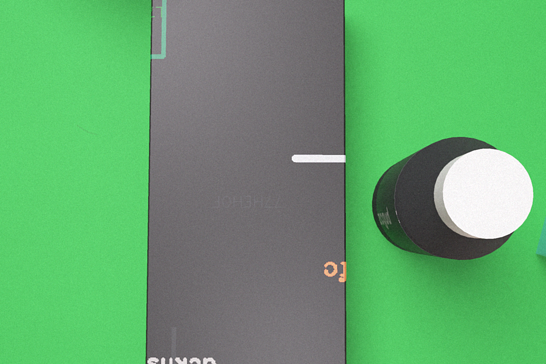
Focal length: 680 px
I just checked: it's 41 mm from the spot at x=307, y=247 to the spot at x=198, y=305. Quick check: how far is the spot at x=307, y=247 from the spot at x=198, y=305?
Straight line: 41 mm.
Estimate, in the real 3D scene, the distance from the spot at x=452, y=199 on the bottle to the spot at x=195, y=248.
I get 90 mm.
